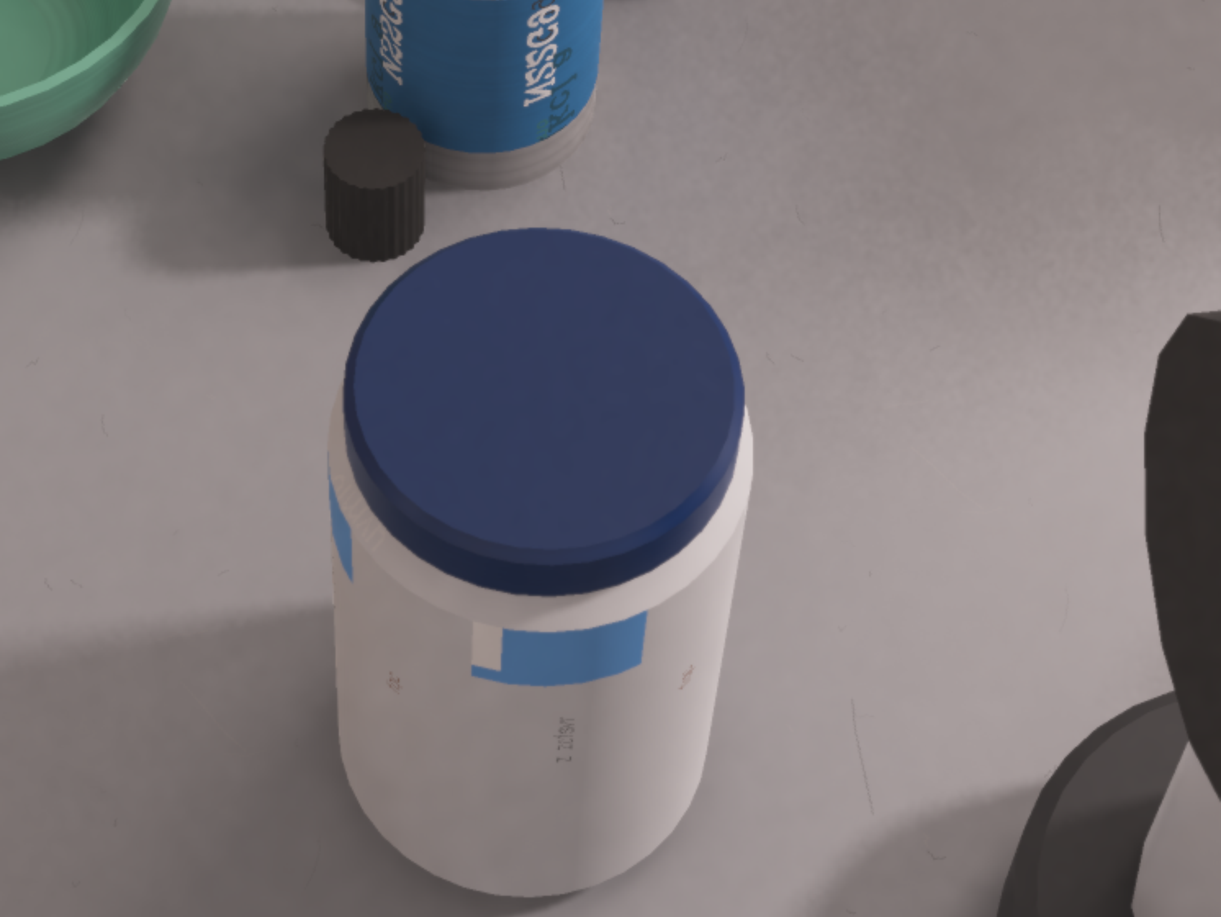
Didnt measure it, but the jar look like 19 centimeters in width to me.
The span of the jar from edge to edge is 8 centimeters.
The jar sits 54 centimeters from the camera.
